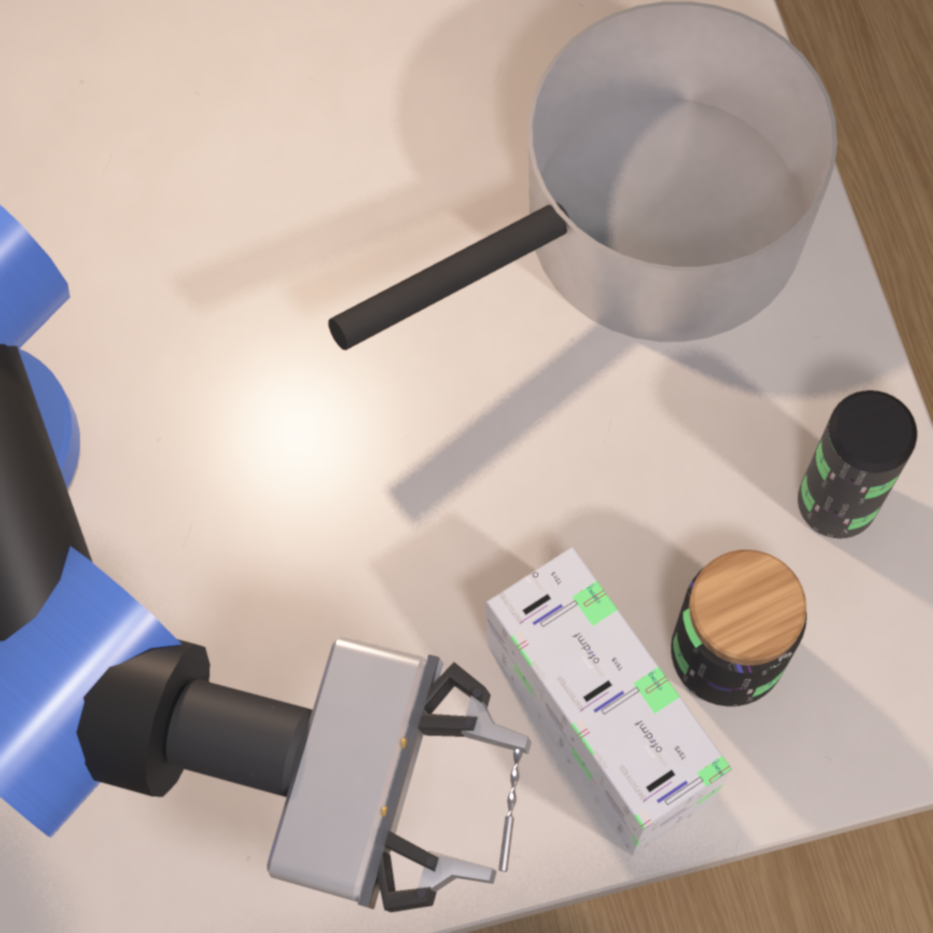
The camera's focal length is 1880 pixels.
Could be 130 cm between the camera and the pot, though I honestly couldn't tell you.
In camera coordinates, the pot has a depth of 133 cm.
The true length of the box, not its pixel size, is 17.7 cm.
